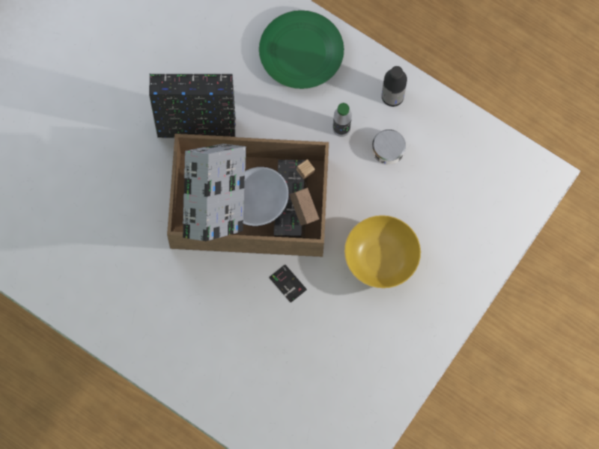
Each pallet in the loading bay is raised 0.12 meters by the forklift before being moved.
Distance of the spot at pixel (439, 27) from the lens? about 5.42 meters
